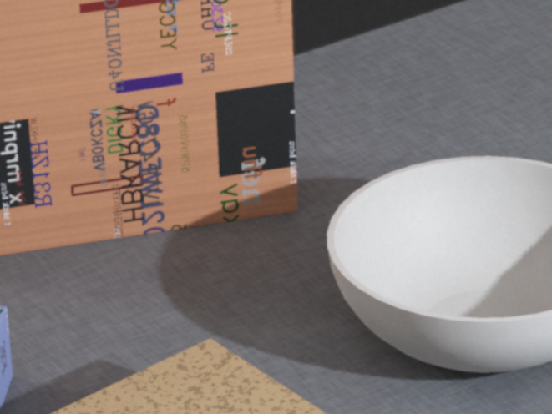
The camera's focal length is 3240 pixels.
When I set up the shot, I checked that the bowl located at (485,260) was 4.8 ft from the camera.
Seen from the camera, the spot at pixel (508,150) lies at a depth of 5.1 ft.
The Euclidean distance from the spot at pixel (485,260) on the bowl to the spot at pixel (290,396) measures 0.5 ft.
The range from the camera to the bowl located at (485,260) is 4.8 ft.
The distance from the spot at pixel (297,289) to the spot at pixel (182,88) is 0.3 ft.
